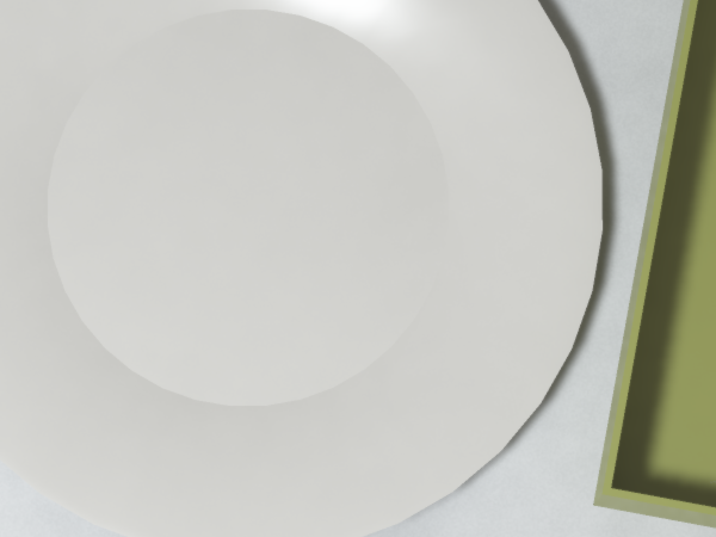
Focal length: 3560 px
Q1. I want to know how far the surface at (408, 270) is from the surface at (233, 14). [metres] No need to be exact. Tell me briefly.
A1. Just about 0.09 m.

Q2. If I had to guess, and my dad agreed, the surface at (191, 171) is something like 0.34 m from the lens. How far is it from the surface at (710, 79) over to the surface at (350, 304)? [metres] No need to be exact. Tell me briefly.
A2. The distance is about 0.12 m.

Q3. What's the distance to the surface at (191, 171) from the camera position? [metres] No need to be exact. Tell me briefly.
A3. I'd estimate 1.01 m.

